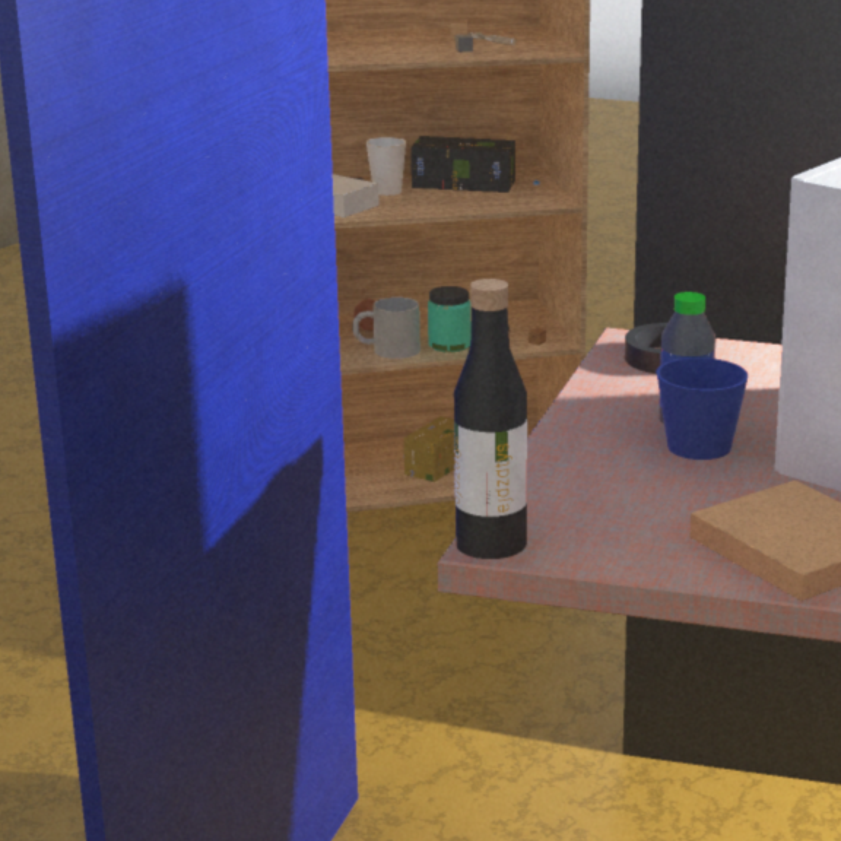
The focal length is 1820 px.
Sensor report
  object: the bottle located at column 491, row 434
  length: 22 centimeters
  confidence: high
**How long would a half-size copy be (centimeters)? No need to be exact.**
11 centimeters.

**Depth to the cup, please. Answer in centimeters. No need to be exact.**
Approximately 158 centimeters.

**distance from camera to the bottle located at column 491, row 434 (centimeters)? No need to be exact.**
Approximately 138 centimeters.

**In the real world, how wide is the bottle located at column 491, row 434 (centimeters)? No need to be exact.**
Approximately 5 centimeters.

